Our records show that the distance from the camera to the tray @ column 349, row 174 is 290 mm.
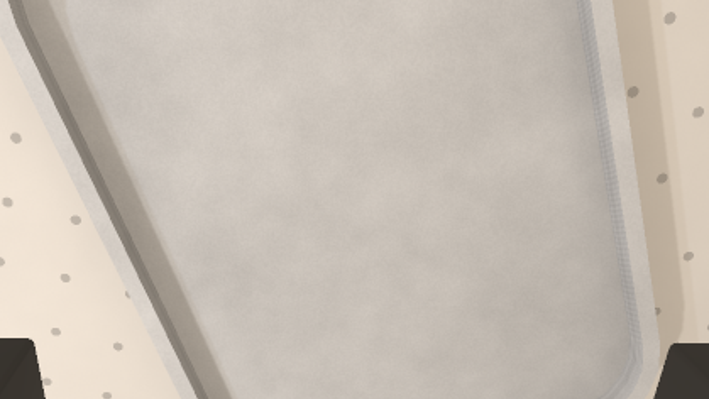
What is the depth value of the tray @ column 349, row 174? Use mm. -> 290 mm
